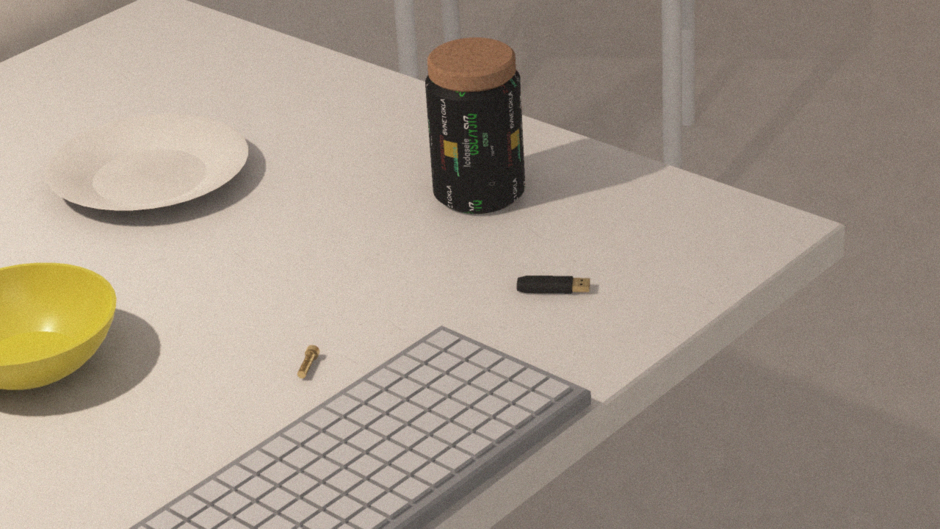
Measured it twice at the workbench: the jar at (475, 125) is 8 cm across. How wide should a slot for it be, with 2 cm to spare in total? 10 cm
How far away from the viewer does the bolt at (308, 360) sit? about 163 cm
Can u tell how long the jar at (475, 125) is about 15 cm
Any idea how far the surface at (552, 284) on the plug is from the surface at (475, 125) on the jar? about 16 cm
